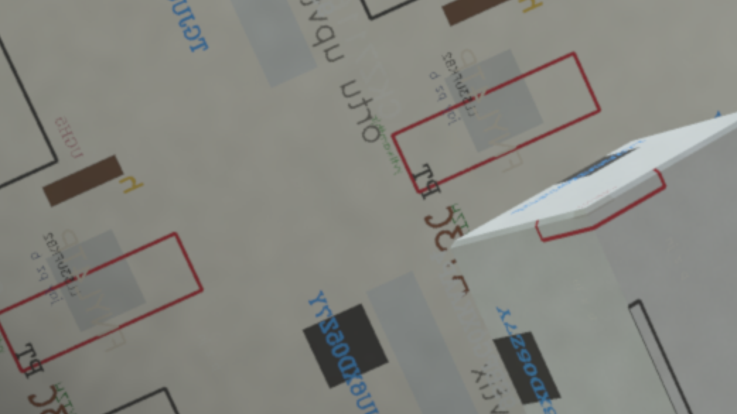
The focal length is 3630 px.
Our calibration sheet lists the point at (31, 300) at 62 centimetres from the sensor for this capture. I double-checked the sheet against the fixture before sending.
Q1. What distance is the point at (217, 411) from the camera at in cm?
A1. 62.2 centimetres

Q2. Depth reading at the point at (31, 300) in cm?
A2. 62 centimetres

